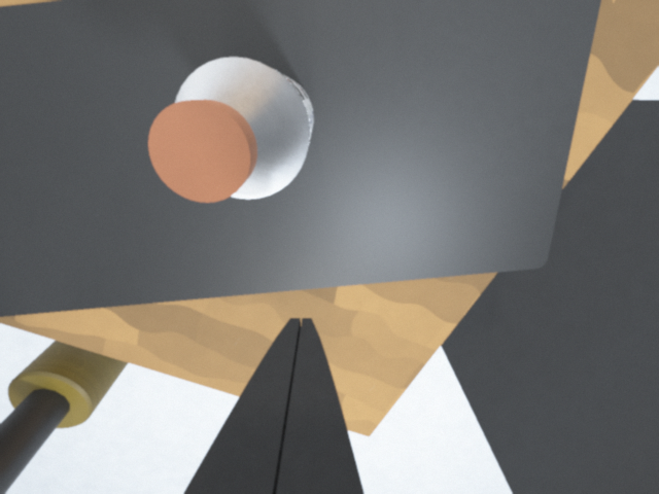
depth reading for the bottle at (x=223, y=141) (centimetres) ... 9.8
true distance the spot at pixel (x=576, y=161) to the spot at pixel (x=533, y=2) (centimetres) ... 13.6
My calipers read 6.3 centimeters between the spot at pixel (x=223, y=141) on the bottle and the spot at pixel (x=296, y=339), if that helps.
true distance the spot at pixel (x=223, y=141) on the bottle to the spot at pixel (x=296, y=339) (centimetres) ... 6.3
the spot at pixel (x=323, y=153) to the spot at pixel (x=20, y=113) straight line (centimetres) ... 24.9
